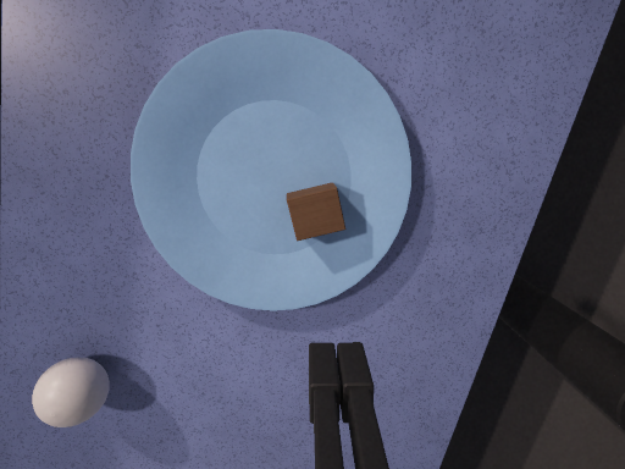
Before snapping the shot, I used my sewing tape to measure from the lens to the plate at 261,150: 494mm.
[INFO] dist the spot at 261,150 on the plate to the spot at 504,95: 332mm.
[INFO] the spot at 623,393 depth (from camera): 618mm.
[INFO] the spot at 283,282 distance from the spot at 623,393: 594mm.
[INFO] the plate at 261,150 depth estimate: 494mm.
